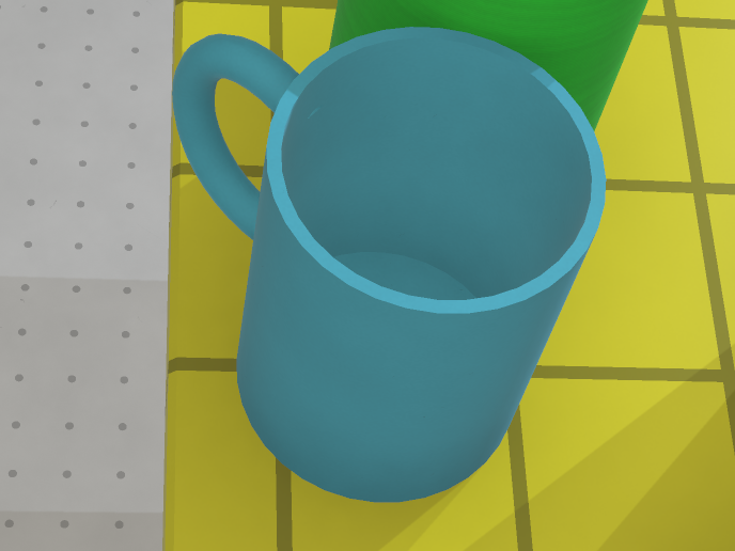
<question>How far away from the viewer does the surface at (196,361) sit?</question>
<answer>0.44 m</answer>
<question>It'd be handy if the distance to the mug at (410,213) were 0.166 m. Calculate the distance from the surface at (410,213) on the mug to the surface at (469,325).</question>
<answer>0.092 m</answer>
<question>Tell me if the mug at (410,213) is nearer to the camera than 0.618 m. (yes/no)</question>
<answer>yes</answer>
